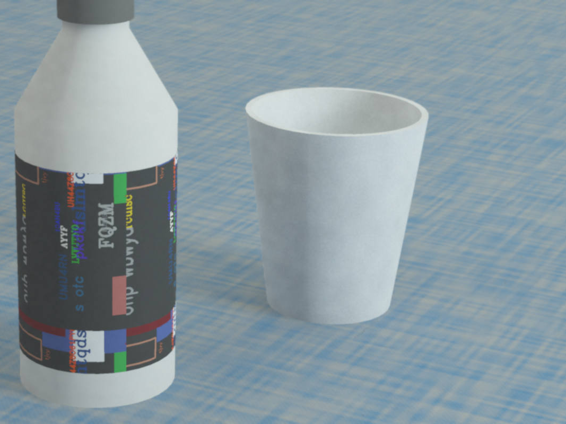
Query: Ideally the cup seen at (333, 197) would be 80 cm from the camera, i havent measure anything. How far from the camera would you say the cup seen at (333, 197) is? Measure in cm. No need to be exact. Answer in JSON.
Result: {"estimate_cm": 70}
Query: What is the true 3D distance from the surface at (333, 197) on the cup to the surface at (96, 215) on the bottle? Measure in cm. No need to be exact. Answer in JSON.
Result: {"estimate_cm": 13}
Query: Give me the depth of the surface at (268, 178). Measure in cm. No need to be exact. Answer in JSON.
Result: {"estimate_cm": 71}
